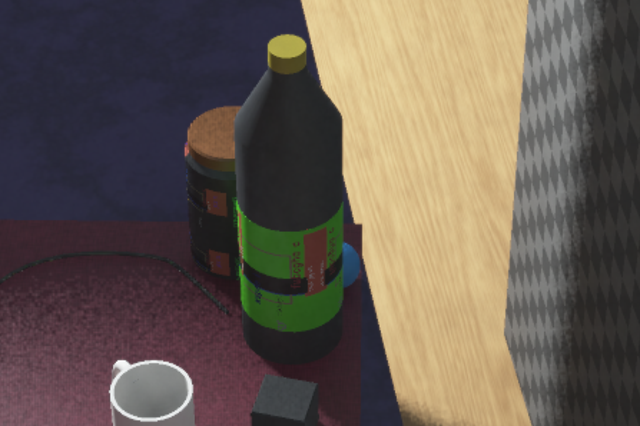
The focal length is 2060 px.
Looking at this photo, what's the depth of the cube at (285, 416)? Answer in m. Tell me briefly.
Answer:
That's 1.67 m.
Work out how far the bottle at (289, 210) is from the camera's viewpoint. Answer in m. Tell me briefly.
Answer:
That's 1.66 m.
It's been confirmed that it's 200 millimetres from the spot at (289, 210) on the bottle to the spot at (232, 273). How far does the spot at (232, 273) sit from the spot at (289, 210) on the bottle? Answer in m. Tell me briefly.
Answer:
No need to estimate: it's 0.2 m.
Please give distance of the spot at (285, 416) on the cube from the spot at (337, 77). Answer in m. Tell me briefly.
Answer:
It comes to 1.58 m.
